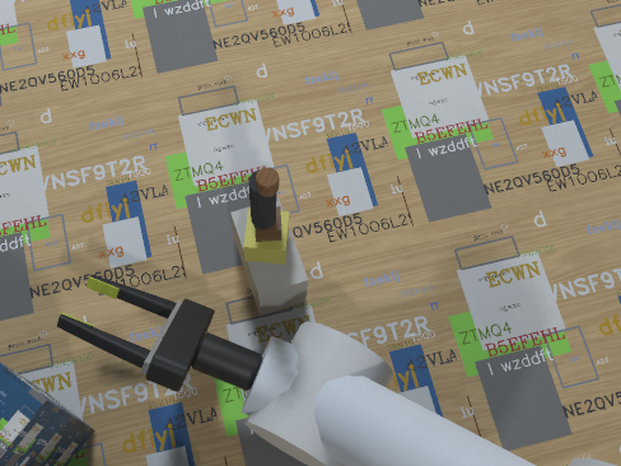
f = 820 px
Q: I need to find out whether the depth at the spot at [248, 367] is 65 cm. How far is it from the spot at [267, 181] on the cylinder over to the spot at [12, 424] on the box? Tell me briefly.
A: 30.3 cm or so.
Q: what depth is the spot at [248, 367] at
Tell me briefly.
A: Around 81.8 cm.
